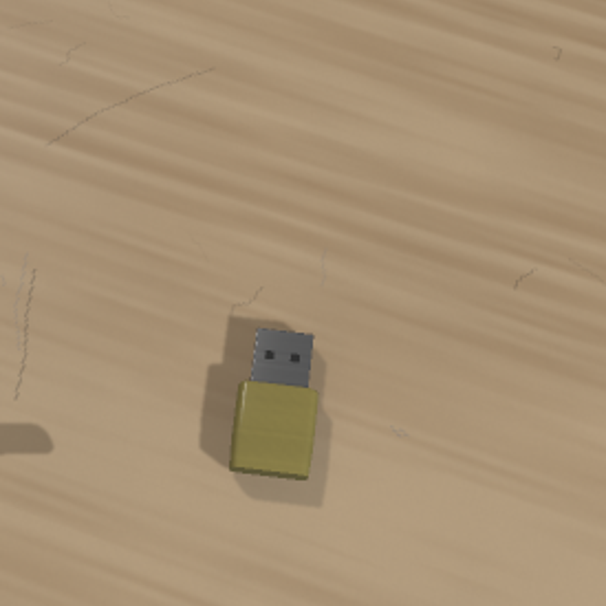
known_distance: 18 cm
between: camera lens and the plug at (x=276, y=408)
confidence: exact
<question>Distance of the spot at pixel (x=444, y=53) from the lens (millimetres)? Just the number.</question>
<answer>221</answer>
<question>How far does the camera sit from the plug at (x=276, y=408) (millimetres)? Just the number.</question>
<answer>180</answer>
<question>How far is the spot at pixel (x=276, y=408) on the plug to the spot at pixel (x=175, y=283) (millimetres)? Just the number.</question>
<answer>38</answer>
